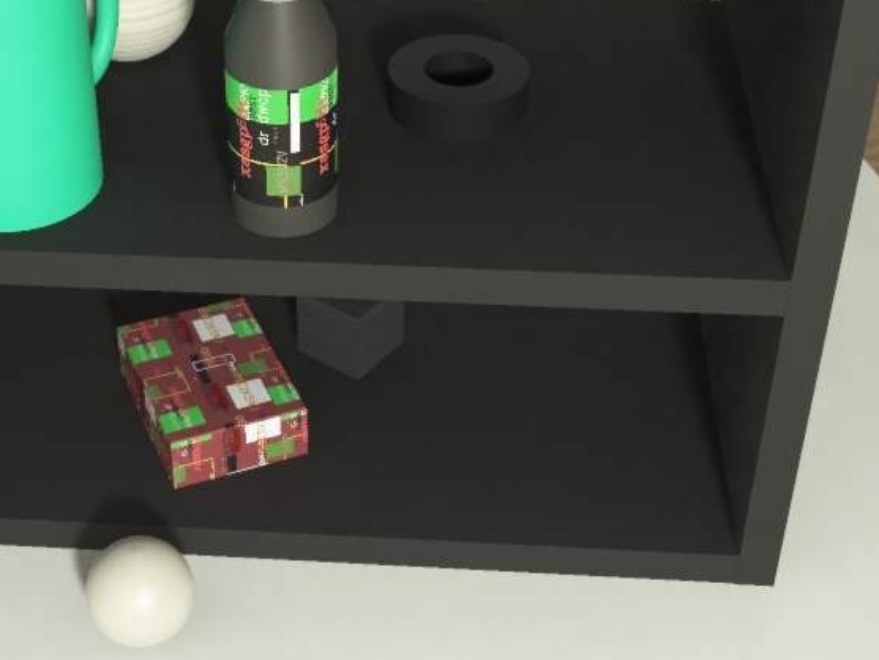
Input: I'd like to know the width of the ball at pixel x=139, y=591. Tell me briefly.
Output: The true width of the ball at pixel x=139, y=591 is 4.6cm.
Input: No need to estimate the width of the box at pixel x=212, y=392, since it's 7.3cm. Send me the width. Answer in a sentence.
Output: The span of the box at pixel x=212, y=392 from edge to edge is 7.3cm.
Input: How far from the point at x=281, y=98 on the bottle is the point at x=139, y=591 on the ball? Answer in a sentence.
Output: Going straight from the point at x=139, y=591 on the ball to the point at x=281, y=98 on the bottle covers 22cm.
